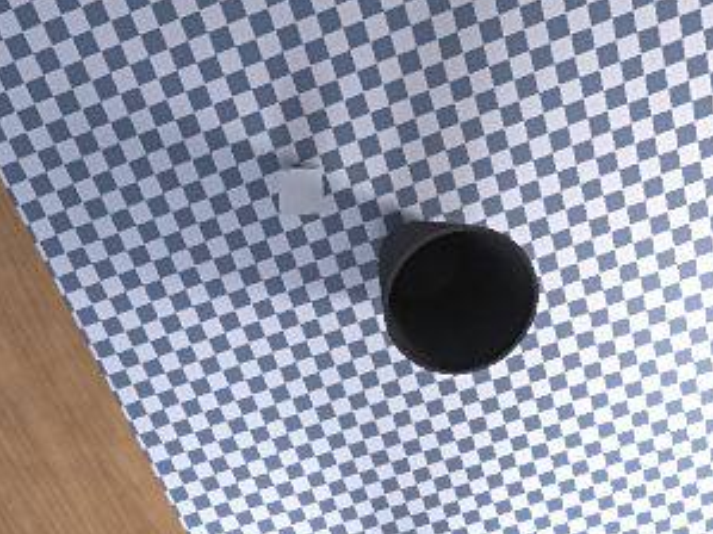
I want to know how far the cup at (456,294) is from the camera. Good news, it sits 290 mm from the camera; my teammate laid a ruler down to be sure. 290 mm
